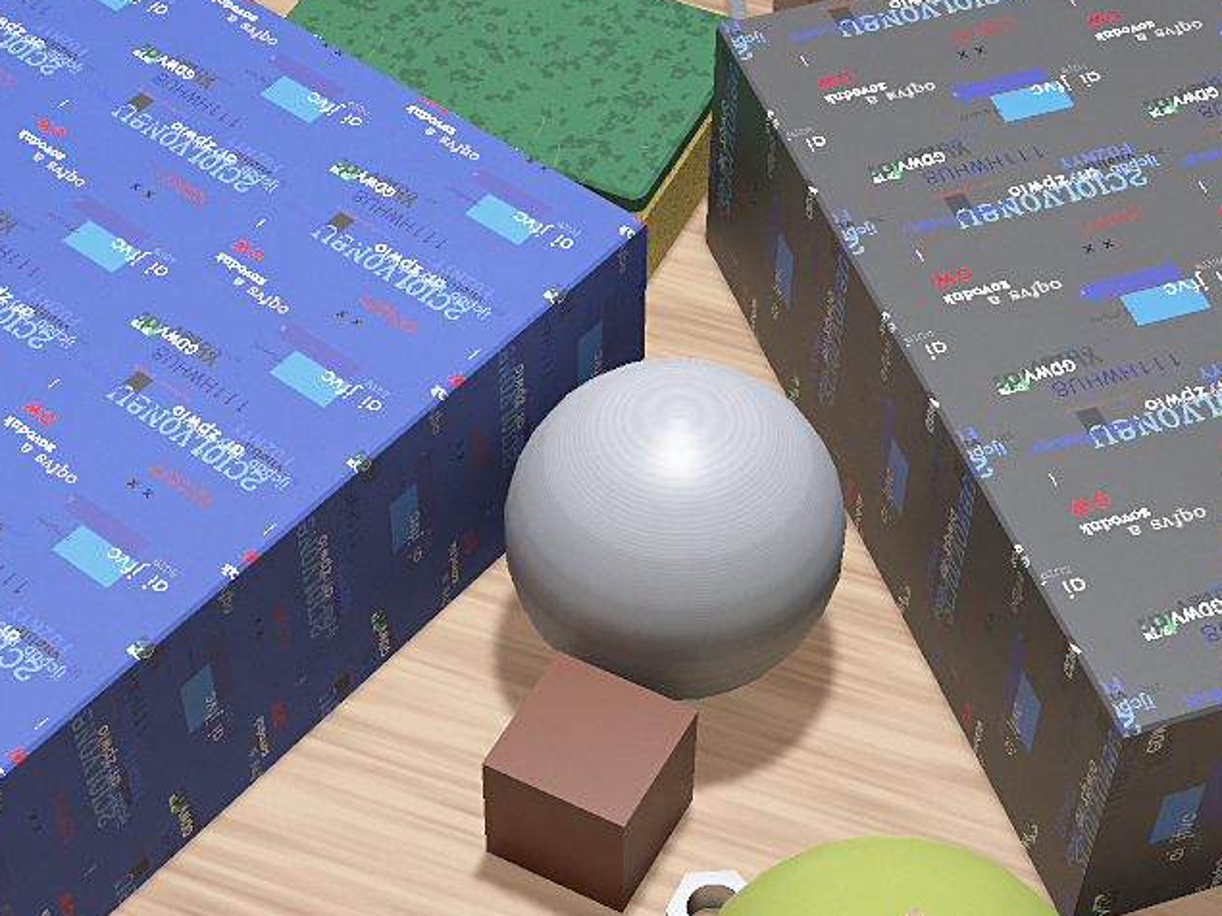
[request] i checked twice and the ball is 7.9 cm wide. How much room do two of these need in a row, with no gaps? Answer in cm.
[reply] 15.8cm
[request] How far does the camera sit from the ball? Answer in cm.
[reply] 58.4cm
